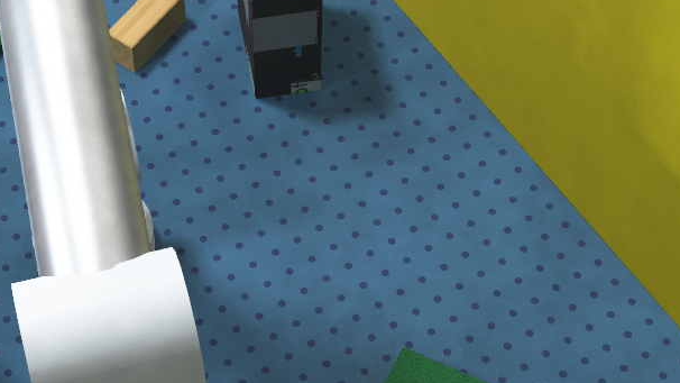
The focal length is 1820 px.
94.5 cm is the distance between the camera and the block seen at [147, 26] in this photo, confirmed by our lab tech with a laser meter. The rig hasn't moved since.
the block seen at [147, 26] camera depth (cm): 94.5
